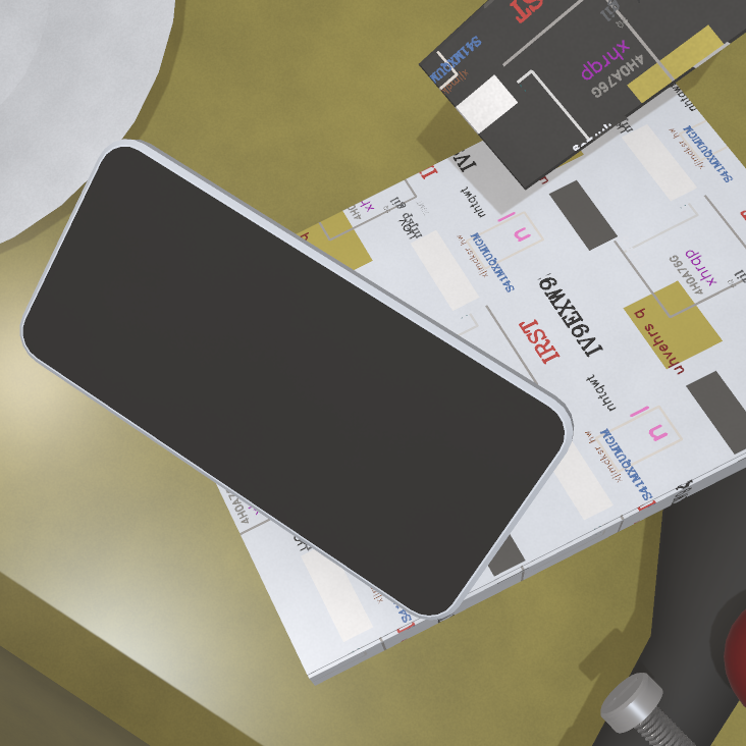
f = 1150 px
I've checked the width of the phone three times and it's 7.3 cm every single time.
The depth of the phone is 31.7 cm.
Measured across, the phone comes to 7.3 cm.
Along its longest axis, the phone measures 15 cm.
